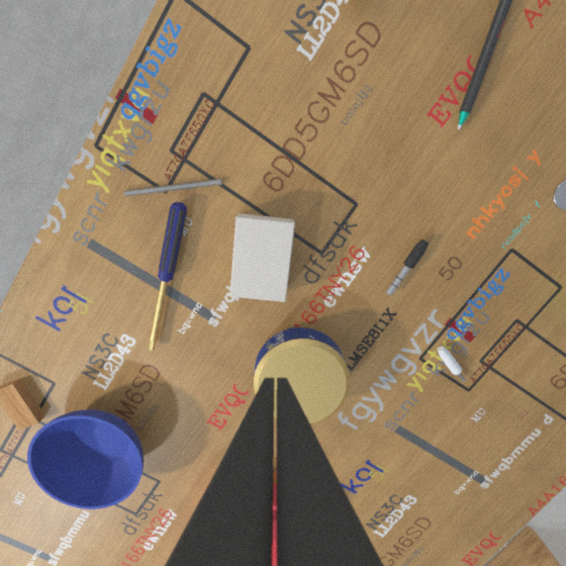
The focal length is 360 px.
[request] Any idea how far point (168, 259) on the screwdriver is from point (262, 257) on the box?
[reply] about 81 mm
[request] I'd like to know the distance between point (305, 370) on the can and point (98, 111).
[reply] about 979 mm
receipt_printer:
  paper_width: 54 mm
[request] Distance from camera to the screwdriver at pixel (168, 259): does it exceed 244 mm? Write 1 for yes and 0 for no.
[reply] 1
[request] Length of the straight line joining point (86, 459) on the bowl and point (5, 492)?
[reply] about 101 mm
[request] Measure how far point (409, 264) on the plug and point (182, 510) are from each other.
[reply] about 349 mm
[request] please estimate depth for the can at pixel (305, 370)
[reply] about 309 mm
